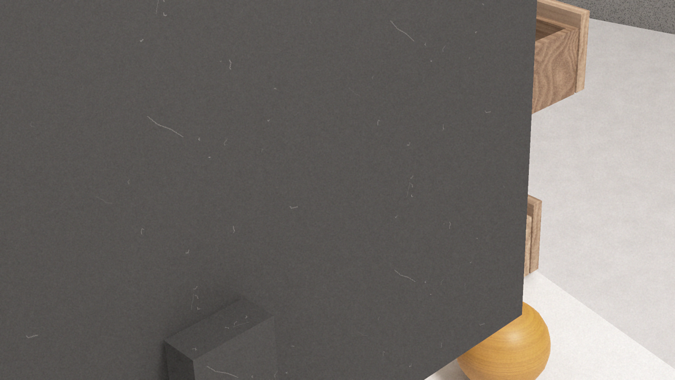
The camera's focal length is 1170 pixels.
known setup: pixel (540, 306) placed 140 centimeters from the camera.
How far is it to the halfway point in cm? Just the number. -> 70
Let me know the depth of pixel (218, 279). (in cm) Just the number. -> 79.6
